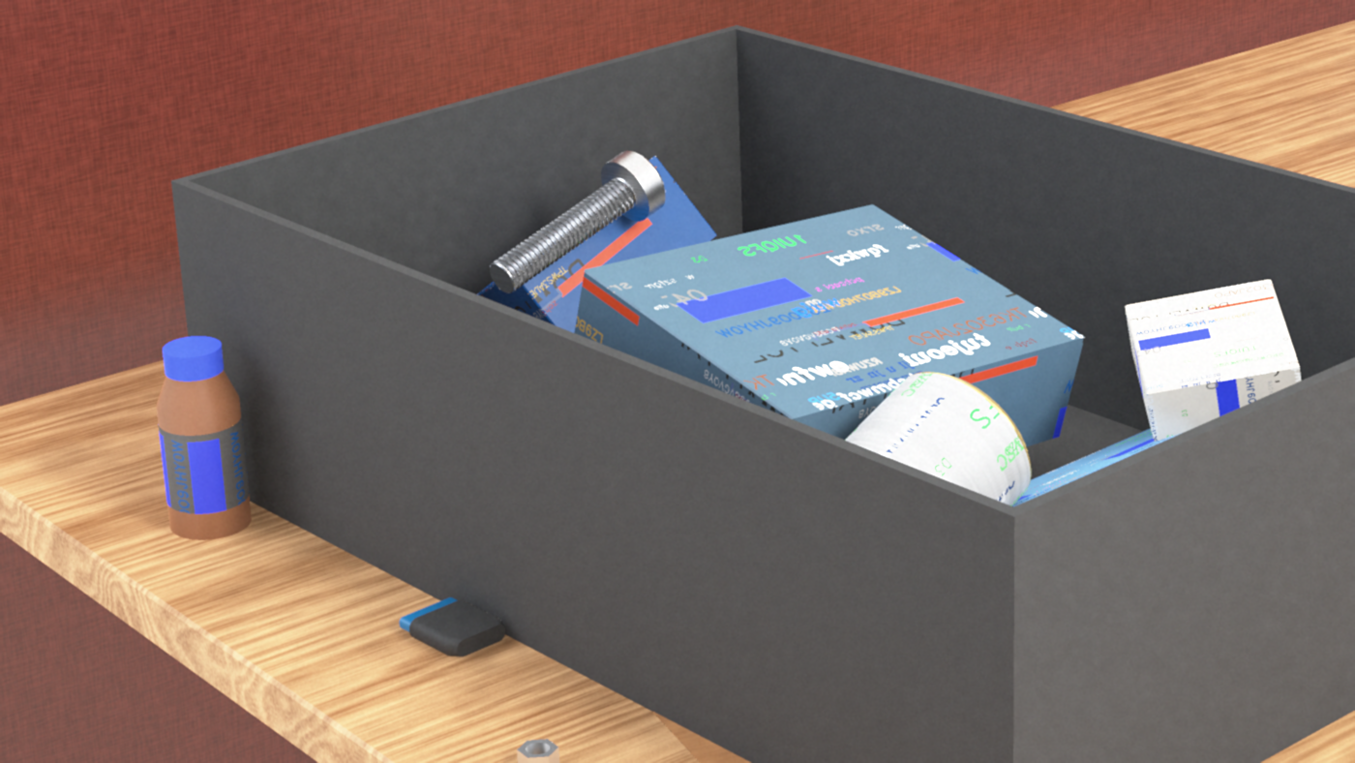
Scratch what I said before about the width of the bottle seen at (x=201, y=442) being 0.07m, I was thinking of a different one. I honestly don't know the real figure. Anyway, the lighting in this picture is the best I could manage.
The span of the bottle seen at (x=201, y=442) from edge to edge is 0.04m.
